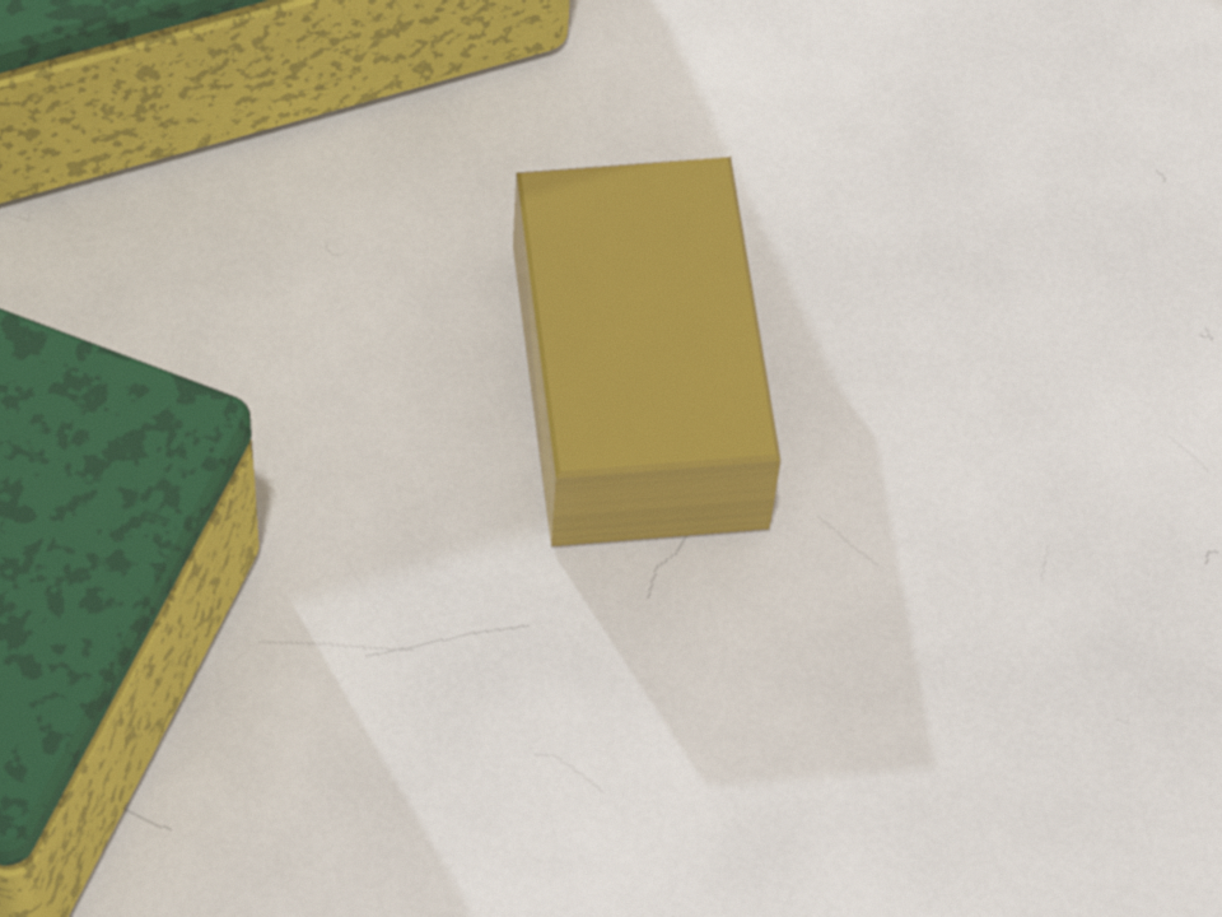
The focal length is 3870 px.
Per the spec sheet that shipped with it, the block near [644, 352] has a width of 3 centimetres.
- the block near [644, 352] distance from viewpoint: 50 centimetres
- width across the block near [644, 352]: 3 centimetres
